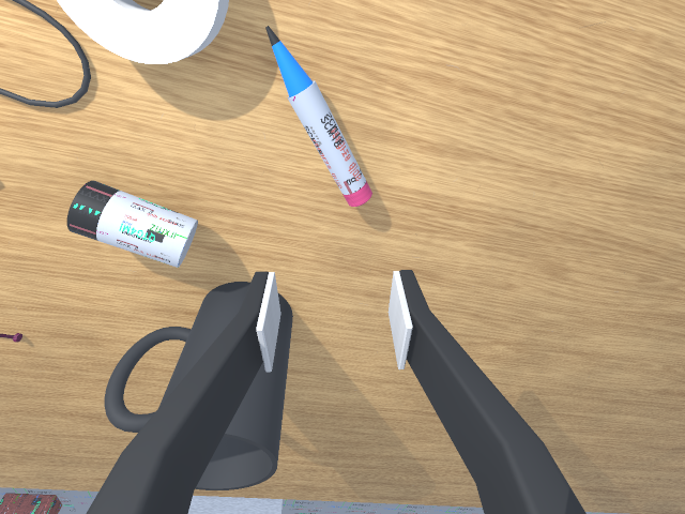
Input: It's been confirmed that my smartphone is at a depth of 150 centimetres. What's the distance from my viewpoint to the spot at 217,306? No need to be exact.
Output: Roughly 24 centimetres.
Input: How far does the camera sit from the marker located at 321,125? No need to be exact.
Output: It's roughly 18 centimetres from the lens.
